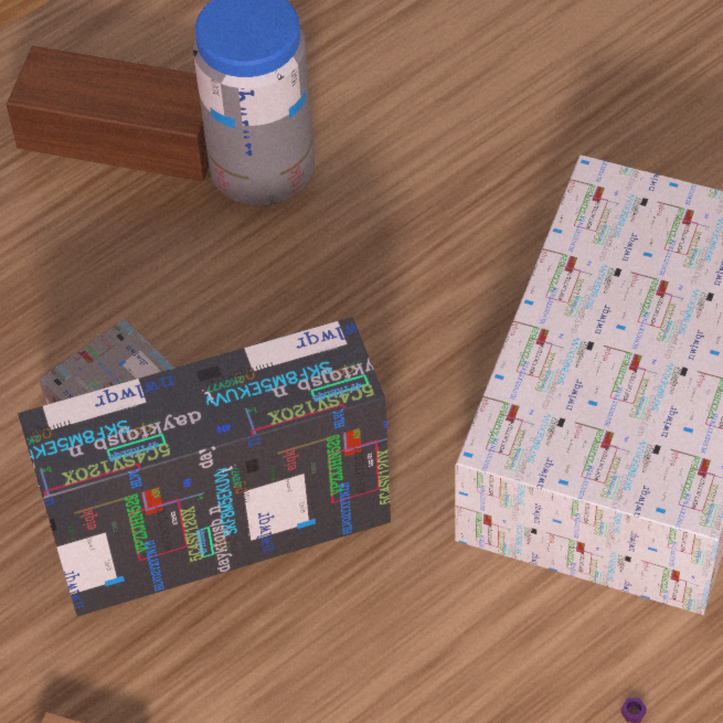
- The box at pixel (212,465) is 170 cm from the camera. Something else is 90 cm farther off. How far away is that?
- 260 cm
